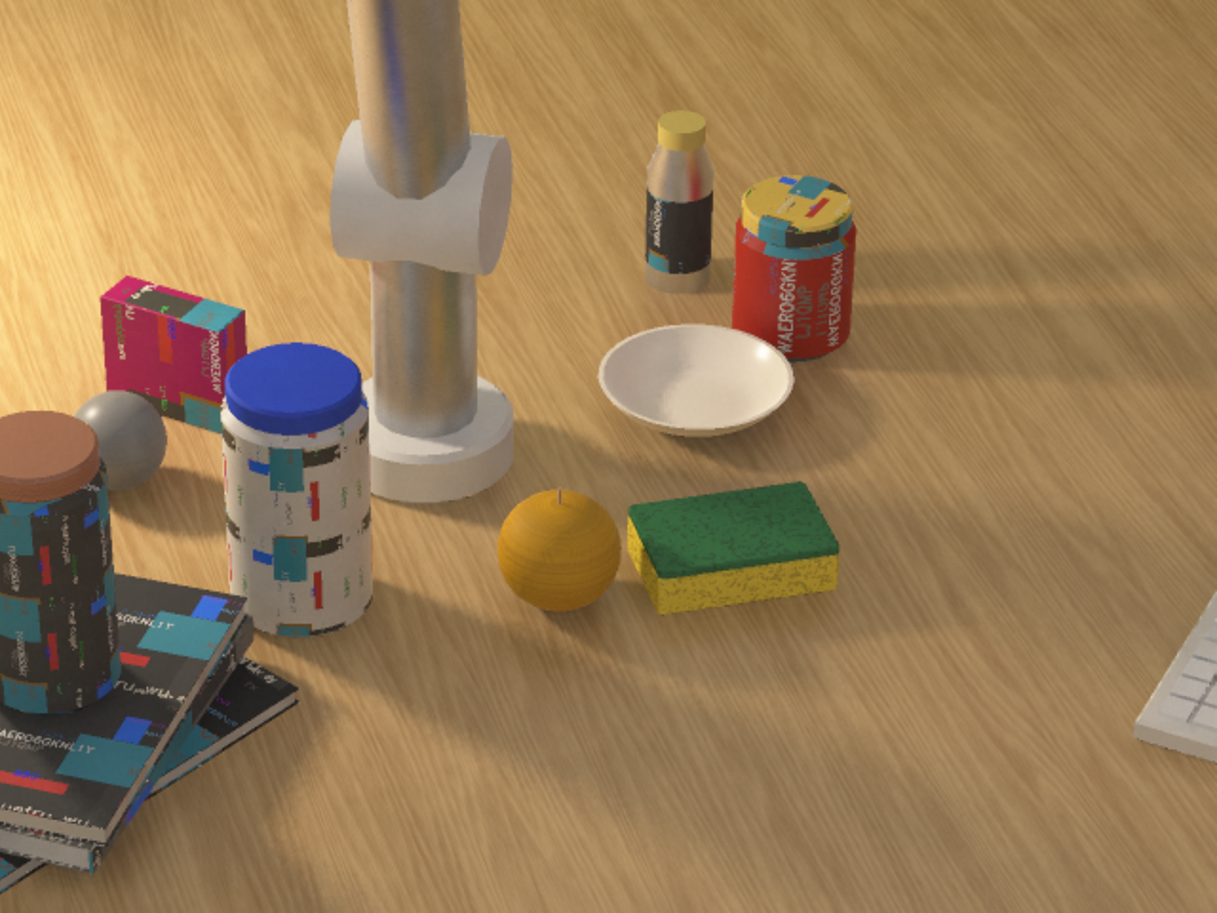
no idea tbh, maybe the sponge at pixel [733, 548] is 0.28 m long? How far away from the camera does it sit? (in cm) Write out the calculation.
Real size ≈ 11.3 cm
Endpoints: (633, 561), (831, 533)
Size in pixels = √((831 − 633)² + (561 − 533)²) = 200 px
Focal length ≈ 3650 px
Depth = focal length × real size ÷ size in pixels = 3650 × 11.3 ÷ 200 = 206.2 cm
